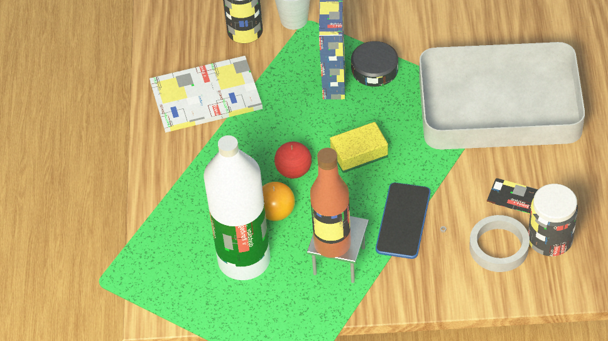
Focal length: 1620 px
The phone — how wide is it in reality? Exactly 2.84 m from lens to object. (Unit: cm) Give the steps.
Depth = 284.0 cm (your figure)
Endpoints: (382, 216), (423, 224)
Apparent span = sqrt((423 - 382)**2 + (224 - 216)**2) = 42 px
Actual span = depth * apparent span / focal length = 284.0 * 42 / 1620 = 7.4 cm
